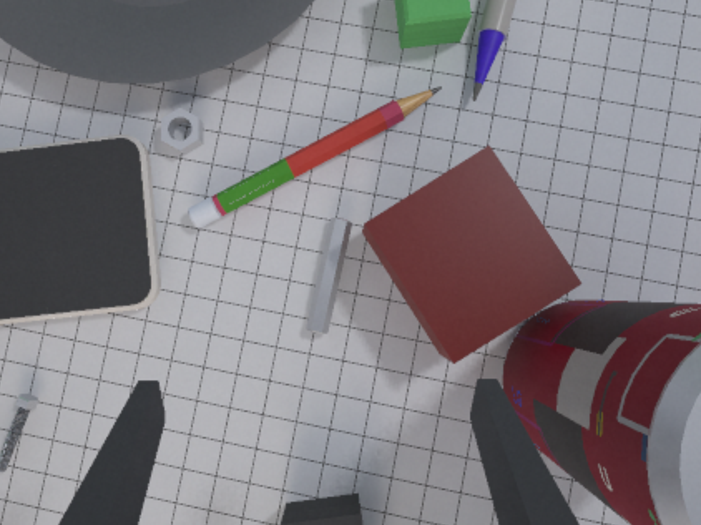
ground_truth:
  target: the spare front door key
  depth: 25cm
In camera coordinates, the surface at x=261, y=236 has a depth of 24.6cm.
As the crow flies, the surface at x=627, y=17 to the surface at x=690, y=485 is 20.4cm.
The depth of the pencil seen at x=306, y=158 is 23.8cm.
